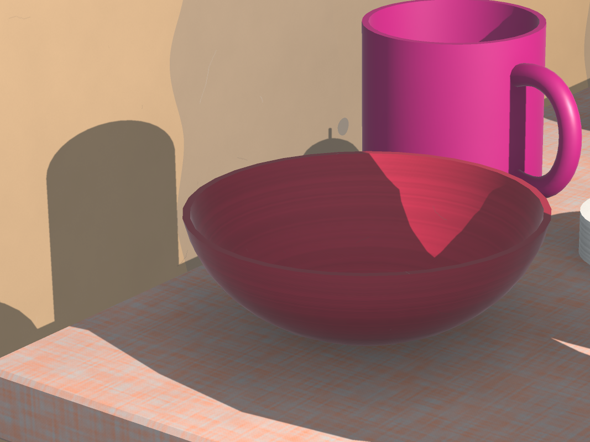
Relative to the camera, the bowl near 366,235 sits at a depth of 885 millimetres.
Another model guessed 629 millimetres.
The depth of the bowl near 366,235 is 885 millimetres.
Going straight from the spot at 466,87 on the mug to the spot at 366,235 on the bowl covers 80 millimetres.
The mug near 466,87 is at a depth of 904 millimetres.
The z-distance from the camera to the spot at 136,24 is 1187 millimetres.
